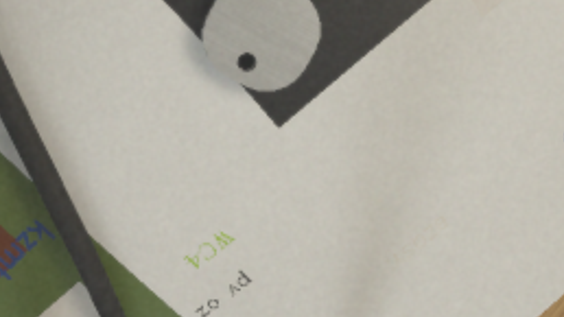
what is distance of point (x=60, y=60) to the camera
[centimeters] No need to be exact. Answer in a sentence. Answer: The depth at point (x=60, y=60) is 10 centimeters.
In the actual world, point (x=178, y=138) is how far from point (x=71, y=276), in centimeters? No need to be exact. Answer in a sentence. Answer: A string stretched from point (x=178, y=138) to point (x=71, y=276) would measure 4 centimeters.
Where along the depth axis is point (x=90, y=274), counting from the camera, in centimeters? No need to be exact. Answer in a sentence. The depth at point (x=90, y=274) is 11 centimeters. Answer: Point (x=90, y=274) is at a depth of 11 centimeters.
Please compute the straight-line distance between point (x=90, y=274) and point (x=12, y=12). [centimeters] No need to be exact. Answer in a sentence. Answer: Going straight from point (x=90, y=274) to point (x=12, y=12) covers 6 centimeters.
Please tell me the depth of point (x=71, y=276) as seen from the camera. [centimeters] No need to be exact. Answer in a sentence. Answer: The distance from the camera to point (x=71, y=276) is 12 centimeters.
